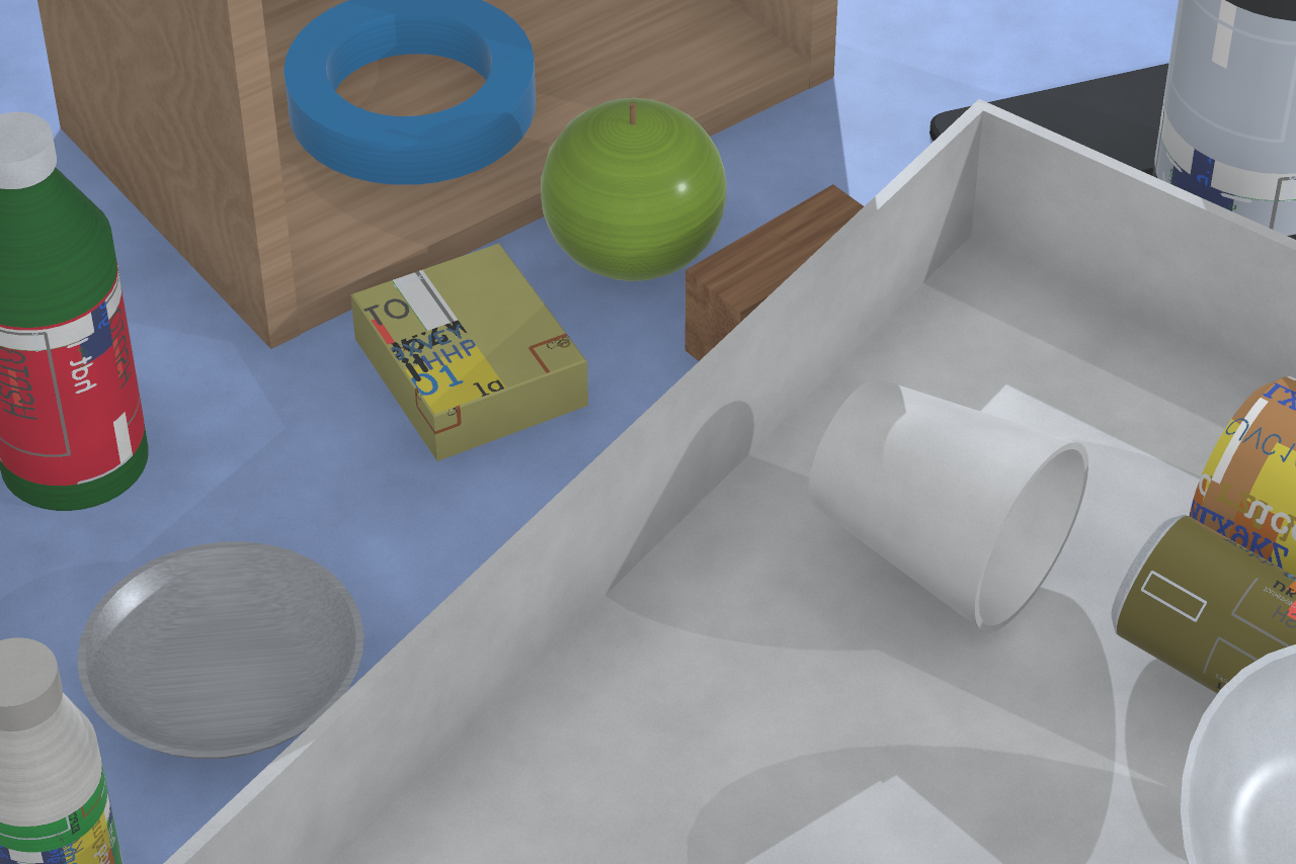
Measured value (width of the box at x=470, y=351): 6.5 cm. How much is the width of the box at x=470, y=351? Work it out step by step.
Physical size = 6.5 cm (from the question)
So the width is 6.5 cm.
